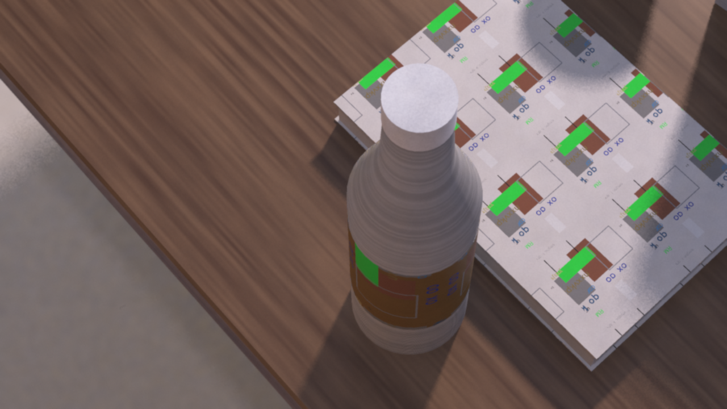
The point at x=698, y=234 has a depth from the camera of 81.3 cm.
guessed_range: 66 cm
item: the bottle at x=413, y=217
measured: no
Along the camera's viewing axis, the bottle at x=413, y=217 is 66.6 cm out.
